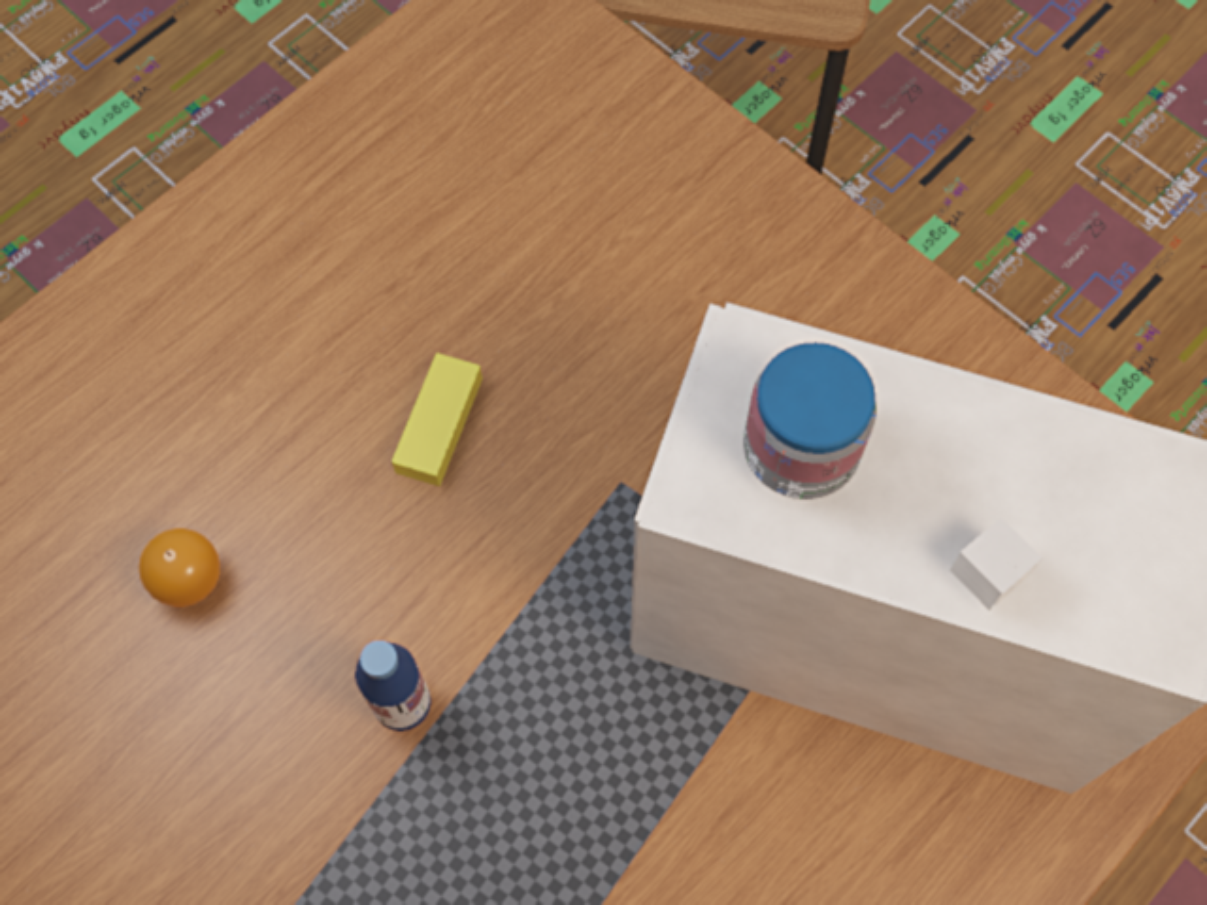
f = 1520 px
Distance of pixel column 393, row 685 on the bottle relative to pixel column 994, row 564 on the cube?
~52.6 centimeters
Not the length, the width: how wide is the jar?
~8.7 centimeters
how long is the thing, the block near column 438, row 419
~13.2 centimeters
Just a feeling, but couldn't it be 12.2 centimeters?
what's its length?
~13.2 centimeters
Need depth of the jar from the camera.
~105 centimeters
